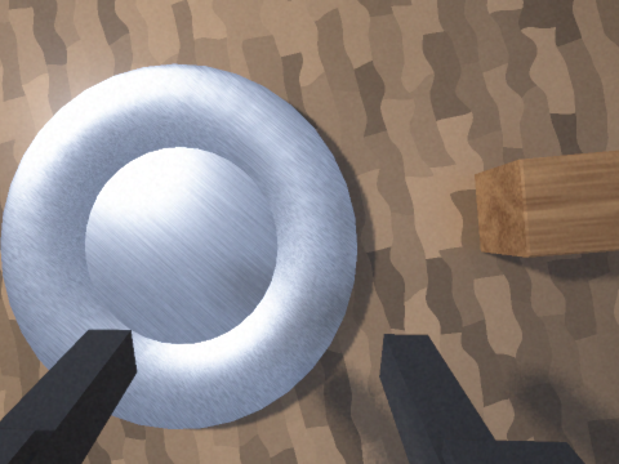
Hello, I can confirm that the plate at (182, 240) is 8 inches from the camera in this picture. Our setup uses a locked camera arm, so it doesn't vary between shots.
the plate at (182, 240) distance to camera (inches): 8
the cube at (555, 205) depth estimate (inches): 6.5
